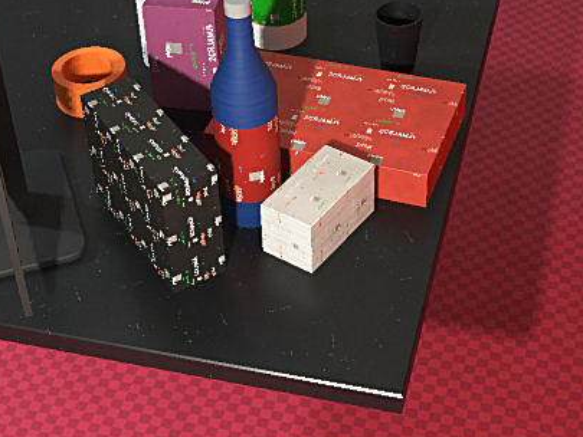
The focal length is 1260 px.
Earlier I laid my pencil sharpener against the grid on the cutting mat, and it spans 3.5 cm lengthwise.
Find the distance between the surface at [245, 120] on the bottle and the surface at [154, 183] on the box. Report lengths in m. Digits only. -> 0.14
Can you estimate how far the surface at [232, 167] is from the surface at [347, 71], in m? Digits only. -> 0.29
